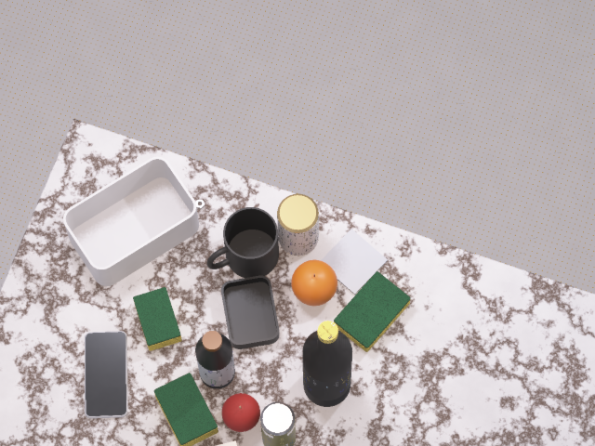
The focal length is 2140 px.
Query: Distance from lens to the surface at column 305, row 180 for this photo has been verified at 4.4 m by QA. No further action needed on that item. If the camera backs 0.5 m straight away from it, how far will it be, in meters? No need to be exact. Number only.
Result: 4.9
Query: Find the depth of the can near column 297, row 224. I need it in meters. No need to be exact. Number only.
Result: 3.4
